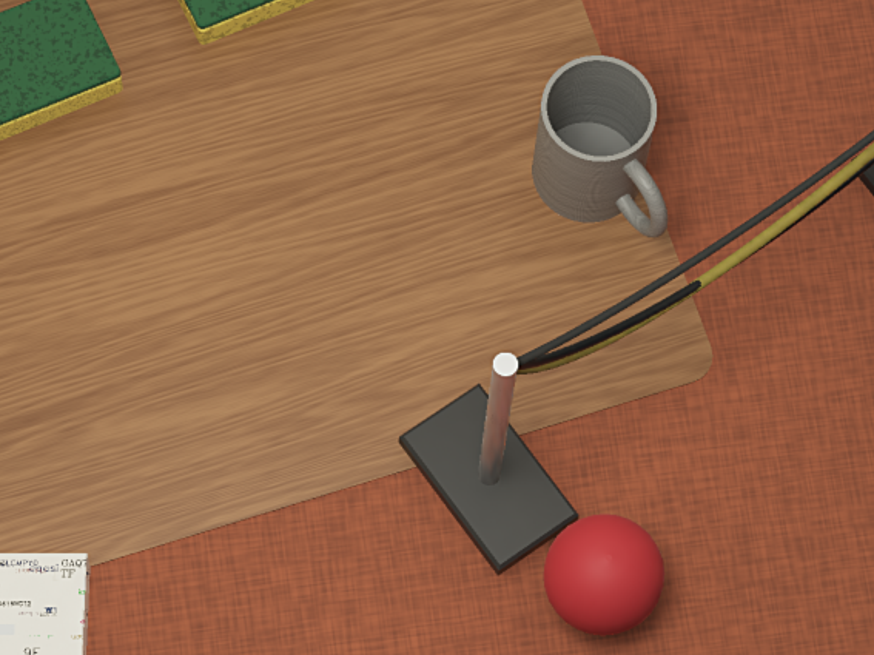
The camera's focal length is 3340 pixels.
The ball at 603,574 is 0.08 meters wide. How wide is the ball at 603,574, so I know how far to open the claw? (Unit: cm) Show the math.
True size = 8.0 cm (from the question)
Answer: 8.0 cm
